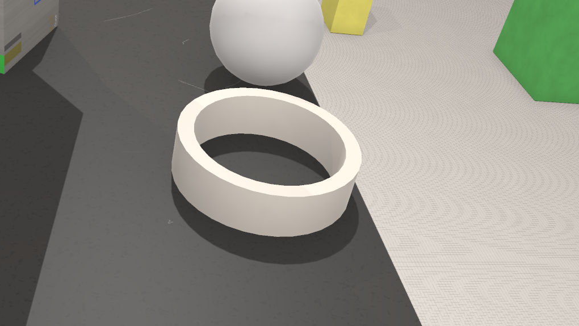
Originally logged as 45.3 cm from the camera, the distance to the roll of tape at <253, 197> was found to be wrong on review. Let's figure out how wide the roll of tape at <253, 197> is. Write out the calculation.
Depth: about 36.5 cm
Opposite edges: (176, 132), (351, 191)
Size in pixels = sqrt((351 - 176)^2 + (191 - 132)^2) = 185 px
Focal length: about 770 px
Real size = depth * size in pixels / focal length = 36.5 * 185 / 770 = 8.8 cm
